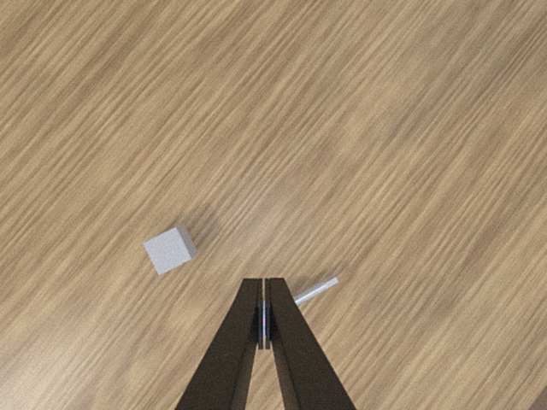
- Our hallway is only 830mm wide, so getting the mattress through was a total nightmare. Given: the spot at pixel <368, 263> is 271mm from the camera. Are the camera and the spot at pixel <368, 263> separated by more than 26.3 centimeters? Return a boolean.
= true
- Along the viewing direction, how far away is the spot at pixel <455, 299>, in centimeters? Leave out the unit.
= 27.7
